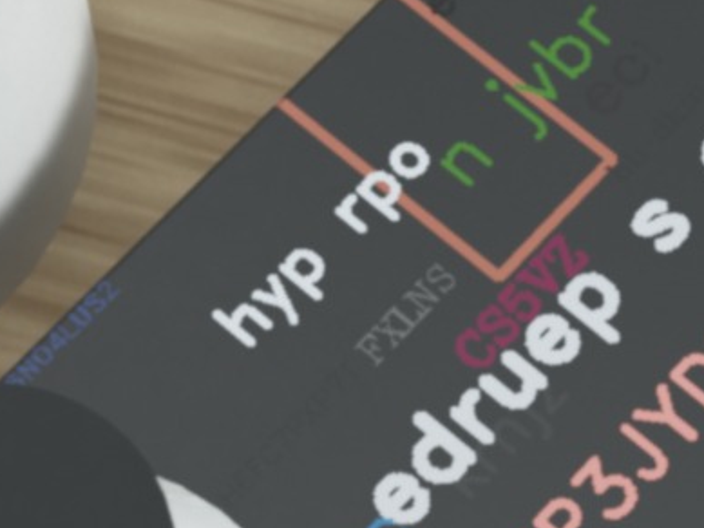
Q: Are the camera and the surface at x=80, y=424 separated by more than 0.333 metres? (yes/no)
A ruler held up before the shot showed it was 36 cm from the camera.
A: yes
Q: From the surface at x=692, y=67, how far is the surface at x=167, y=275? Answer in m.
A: 0.075 metres
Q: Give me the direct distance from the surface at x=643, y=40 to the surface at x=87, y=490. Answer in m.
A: 0.176 metres
